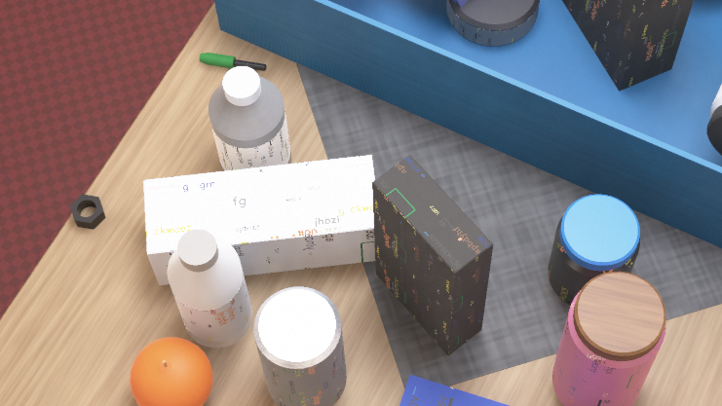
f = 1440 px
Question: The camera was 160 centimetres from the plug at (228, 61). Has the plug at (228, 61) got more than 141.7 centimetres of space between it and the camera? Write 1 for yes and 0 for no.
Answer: 1

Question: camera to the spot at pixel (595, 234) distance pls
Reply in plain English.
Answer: Measured from the camera, the spot at pixel (595, 234) is 138.2 centimetres away.

